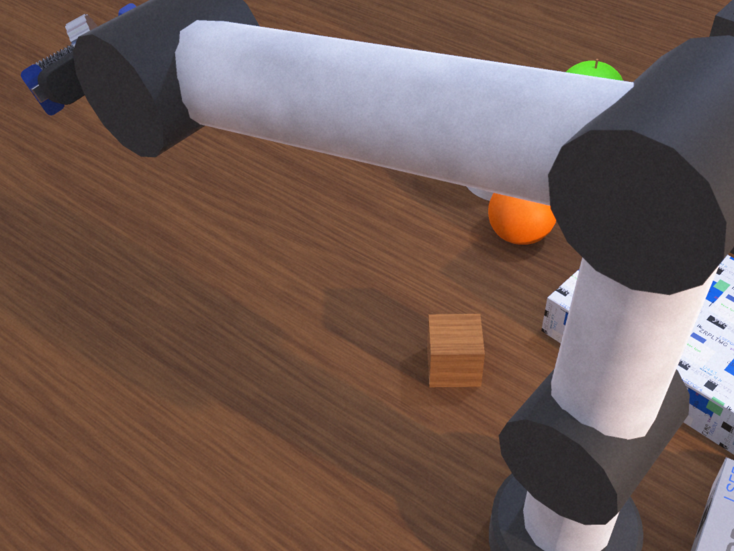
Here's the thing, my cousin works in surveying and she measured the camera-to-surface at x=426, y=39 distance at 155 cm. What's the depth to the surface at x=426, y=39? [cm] The camera is 155 cm from the surface at x=426, y=39.
